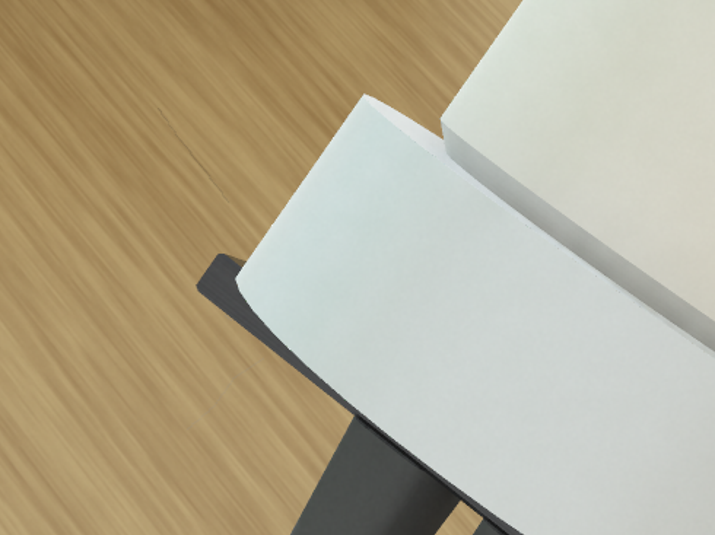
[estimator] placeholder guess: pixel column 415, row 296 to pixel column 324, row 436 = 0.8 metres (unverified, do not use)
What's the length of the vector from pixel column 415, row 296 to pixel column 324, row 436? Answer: 0.436 metres.
